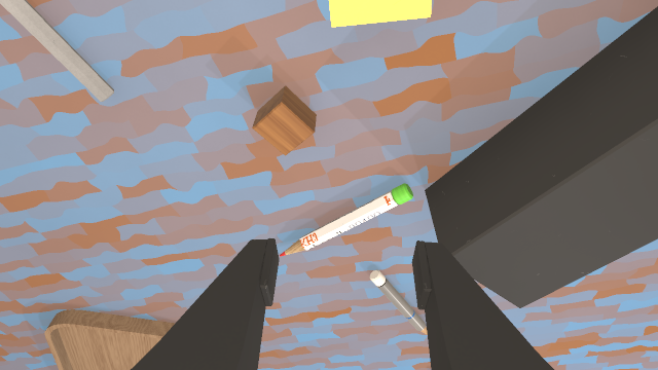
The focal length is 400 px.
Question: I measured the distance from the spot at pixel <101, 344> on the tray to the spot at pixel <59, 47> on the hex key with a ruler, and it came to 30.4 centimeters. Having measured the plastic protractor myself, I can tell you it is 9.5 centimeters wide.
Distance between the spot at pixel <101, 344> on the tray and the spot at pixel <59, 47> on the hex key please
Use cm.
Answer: 30.4 centimeters

